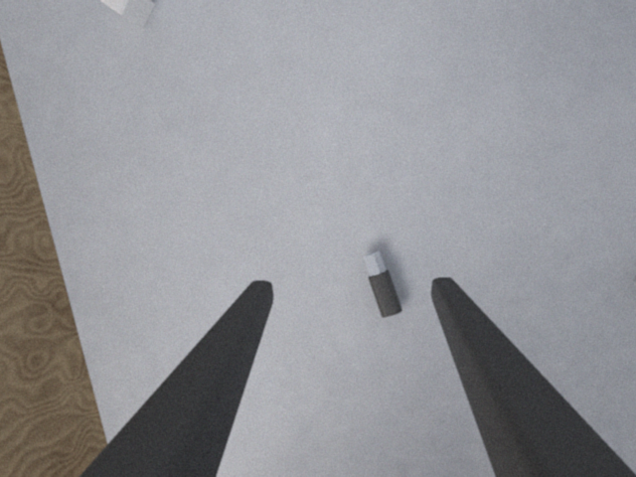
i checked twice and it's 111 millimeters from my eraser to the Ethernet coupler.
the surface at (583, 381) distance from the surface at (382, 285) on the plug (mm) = 151
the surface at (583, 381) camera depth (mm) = 200
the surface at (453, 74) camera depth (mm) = 213
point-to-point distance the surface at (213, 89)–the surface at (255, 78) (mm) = 37
